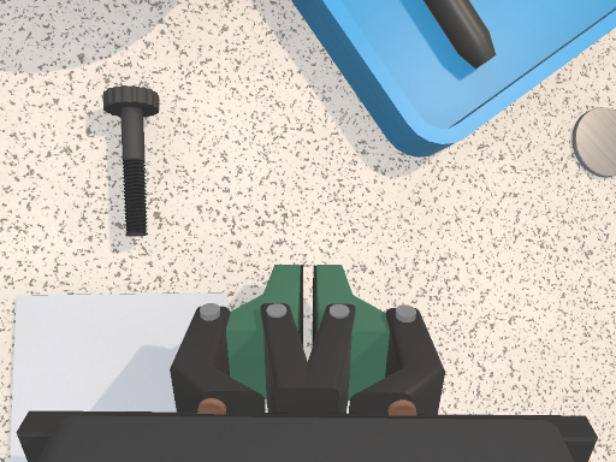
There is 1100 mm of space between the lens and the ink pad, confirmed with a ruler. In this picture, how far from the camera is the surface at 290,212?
155 mm

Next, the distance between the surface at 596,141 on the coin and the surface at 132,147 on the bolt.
149 mm

